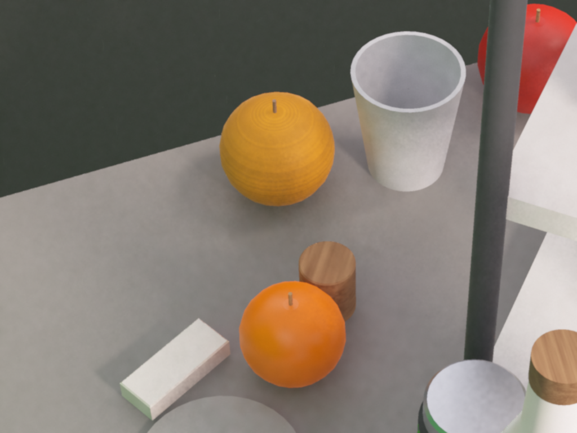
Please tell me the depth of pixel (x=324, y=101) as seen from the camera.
157.6 cm

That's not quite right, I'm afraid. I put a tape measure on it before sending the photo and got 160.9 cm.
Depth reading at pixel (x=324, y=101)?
160.9 cm

